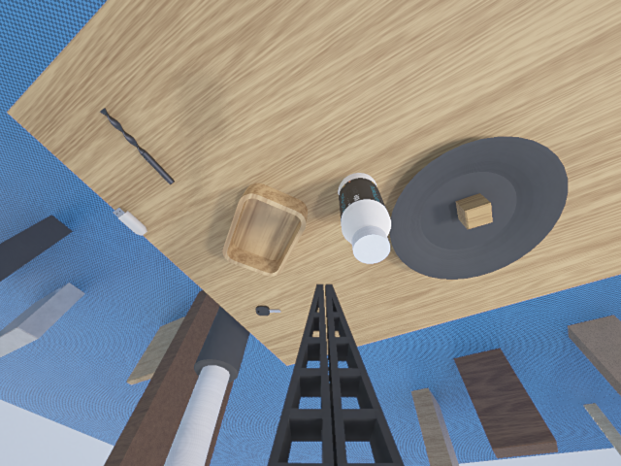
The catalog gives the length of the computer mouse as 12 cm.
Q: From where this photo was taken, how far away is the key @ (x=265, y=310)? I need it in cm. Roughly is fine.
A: 43 cm
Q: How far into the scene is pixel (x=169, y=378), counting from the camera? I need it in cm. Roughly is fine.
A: 121 cm
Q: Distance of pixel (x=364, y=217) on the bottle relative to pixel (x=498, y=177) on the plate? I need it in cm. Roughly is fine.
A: 18 cm
